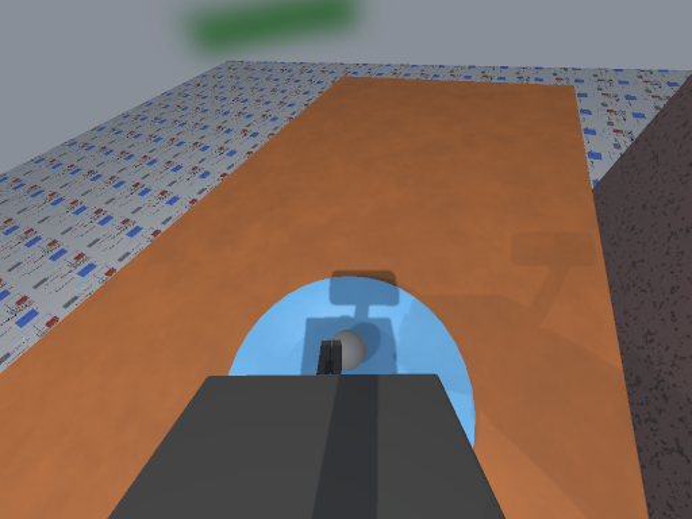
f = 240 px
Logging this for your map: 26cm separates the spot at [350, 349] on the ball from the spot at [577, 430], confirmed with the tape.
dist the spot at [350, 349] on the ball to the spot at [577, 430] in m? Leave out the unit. 0.26
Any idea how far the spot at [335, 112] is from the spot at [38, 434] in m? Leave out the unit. 0.936
